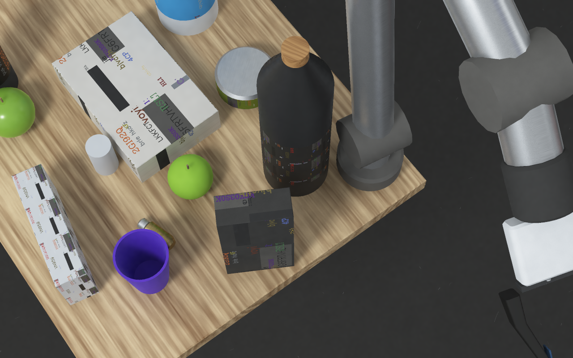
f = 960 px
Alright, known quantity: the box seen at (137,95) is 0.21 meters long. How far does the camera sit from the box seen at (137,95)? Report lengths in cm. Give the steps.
Real span ≈ 21.0 cm, as given
Edges: (91, 37), (184, 152)
Span in the image = √((184 − 91)² + (152 − 37)²) = 148 px
Distance from the camera = focal length × real span ÷ span in the image = 960 × 21.0 ÷ 148 = 136.2 cm
